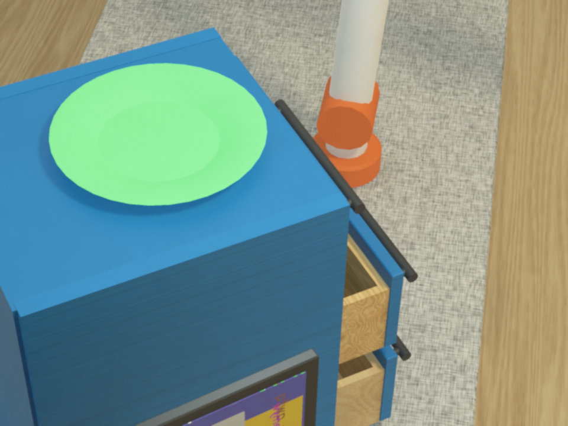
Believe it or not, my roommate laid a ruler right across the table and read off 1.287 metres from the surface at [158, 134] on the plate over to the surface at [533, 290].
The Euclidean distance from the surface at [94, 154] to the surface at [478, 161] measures 0.543 metres.
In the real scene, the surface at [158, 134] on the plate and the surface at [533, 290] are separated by 1.287 metres, point to point.
